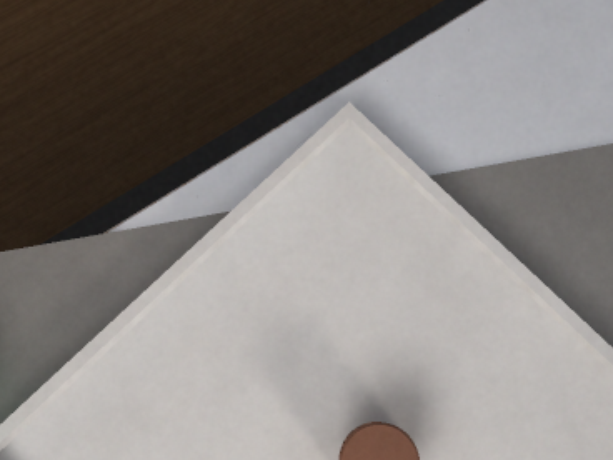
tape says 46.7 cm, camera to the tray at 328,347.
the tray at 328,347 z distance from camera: 46.7 cm
